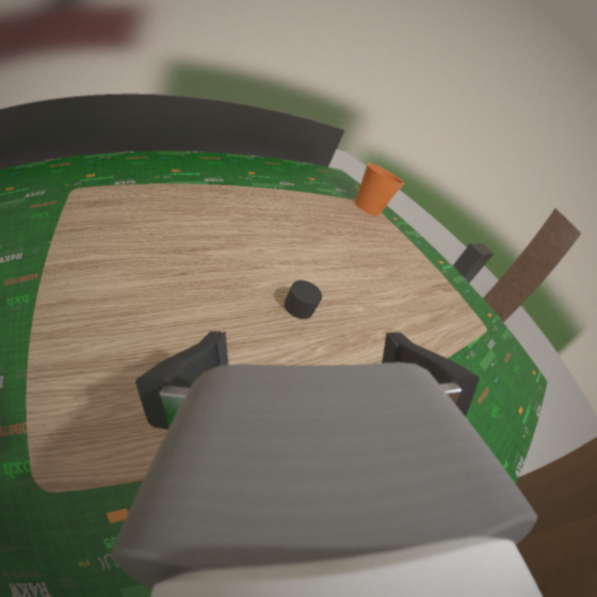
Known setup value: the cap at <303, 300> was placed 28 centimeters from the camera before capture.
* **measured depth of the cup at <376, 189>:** 54.9 centimeters
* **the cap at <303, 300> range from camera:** 28 centimeters
